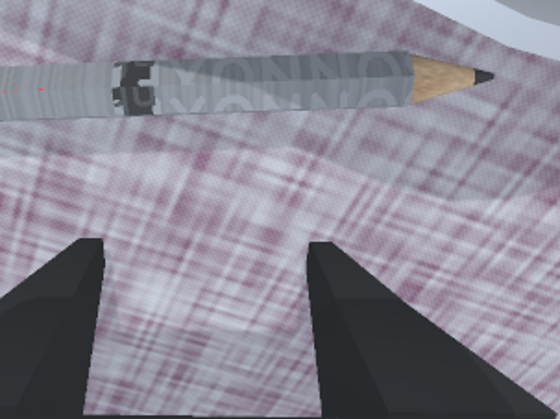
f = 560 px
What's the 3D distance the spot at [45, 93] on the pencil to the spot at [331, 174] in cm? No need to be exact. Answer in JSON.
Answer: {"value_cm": 5}
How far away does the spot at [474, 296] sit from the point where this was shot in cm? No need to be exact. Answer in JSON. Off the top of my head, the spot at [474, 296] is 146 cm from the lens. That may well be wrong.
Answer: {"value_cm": 12}
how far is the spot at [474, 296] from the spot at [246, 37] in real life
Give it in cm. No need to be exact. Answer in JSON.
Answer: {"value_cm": 7}
